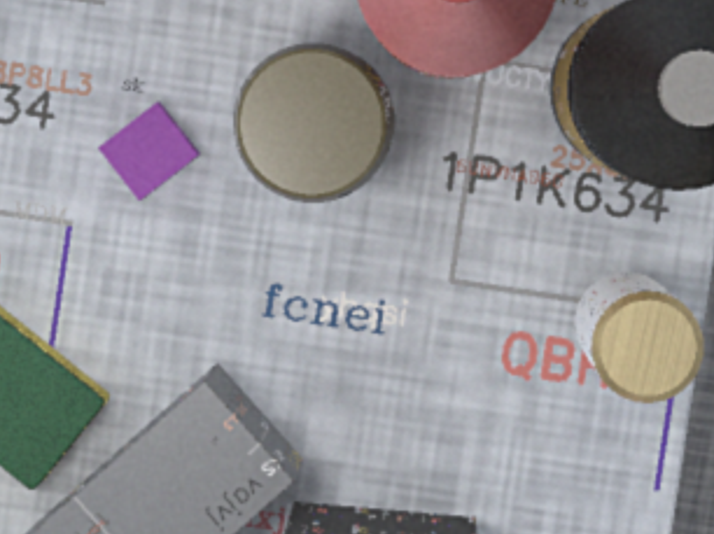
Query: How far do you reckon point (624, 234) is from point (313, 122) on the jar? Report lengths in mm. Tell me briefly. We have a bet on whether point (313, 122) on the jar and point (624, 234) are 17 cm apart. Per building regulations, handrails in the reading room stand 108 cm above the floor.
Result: About 201 mm, straight-line.
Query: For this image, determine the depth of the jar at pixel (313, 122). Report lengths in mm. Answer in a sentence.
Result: Its depth is about 1204 mm.
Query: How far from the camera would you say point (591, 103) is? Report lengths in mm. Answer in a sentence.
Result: I'd estimate 1070 mm.
